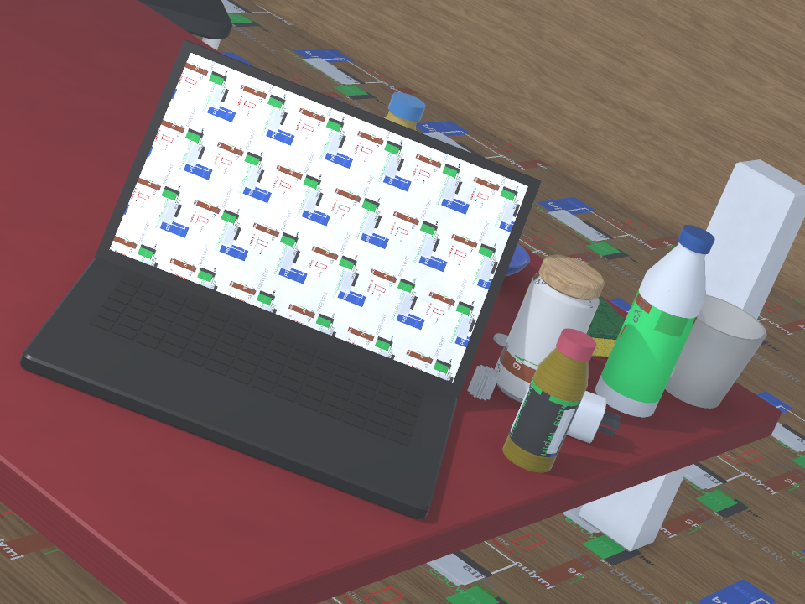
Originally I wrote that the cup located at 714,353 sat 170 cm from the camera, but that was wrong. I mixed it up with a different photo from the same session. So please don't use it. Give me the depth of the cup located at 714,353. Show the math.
Actual size ≈ 5.9 cm
Endpoints: (686, 343), (743, 368)
Apparent size = √((743 − 686)² + (368 − 343)²) = 62 px
Focal length ≈ 2200 px
Distance from the camera = focal length × actual size / apparent size = 2200 × 5.9 / 62 = 209.4 cm
